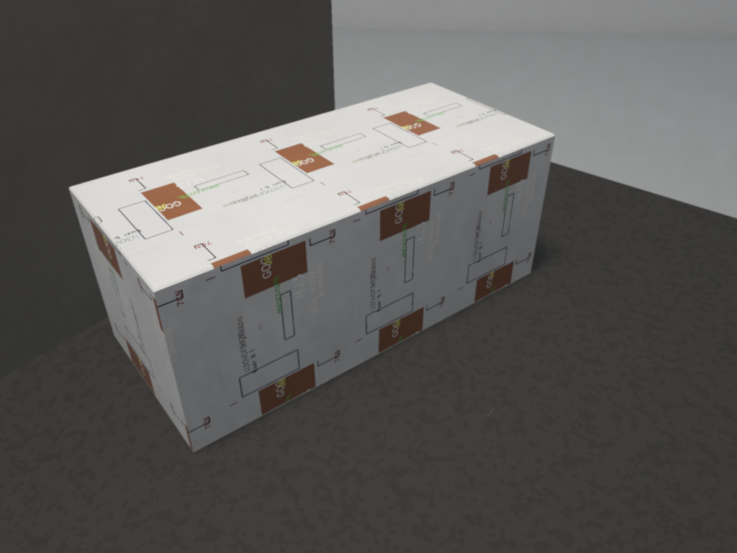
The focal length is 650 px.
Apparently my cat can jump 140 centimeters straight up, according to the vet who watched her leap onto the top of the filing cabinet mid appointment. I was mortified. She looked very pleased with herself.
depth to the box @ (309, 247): 28.4 centimeters
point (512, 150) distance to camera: 34.2 centimeters
